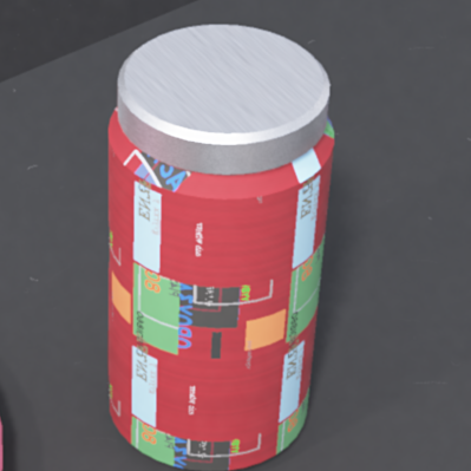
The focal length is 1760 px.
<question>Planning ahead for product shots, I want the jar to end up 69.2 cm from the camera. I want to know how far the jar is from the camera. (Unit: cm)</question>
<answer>53.3 cm</answer>
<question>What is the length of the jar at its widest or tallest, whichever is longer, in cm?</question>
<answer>14.9 cm</answer>
